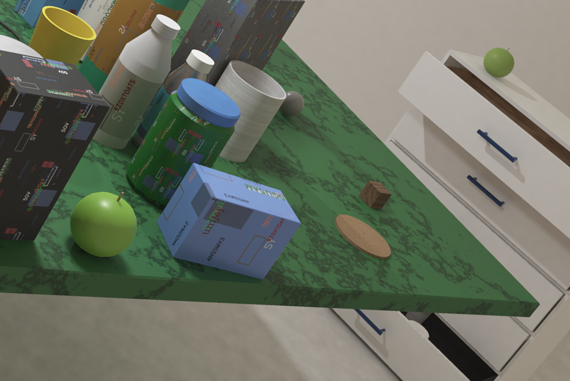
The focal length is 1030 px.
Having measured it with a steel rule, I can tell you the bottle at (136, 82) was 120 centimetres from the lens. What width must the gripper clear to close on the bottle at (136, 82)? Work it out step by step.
Distance from the camera ≈ 120.0 cm, as given
Edges: (113, 68), (156, 93)
Span in the image = √((156 - 113)² + (93 - 68)²) = 50 px
True span = distance from the camera × span in the image / focal length = 120.0 × 50 / 1030 = 5.8 cm
